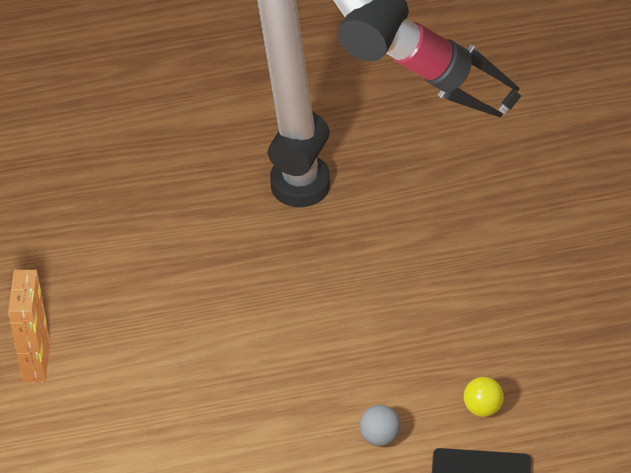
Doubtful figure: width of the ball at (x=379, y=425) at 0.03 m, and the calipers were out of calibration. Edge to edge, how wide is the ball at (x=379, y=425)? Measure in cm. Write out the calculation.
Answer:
Depth ≈ 332.4 cm
Endpoints: (359, 425), (400, 425)
Apparent span = 400 - 359 = 41 px
Focal length ≈ 2080 px
True span = depth × apparent span / focal length = 332.4 × 41 / 2080 = 6.6 cm
